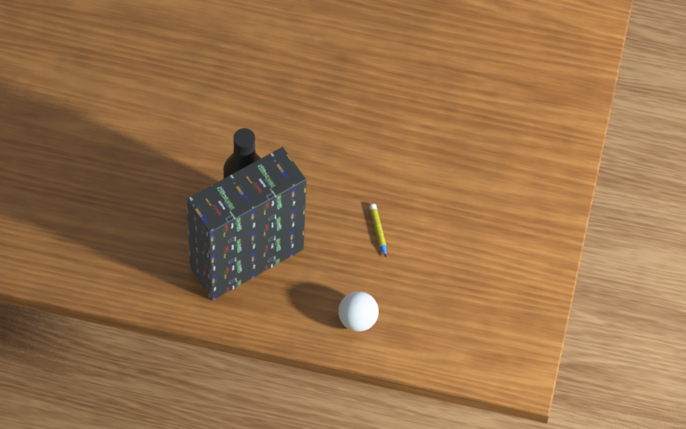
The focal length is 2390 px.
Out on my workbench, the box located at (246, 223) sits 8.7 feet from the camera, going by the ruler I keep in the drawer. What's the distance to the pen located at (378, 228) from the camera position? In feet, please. 9.2 feet.
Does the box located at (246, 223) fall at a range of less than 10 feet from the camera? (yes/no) Yes.
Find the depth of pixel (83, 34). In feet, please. 9.6 feet.
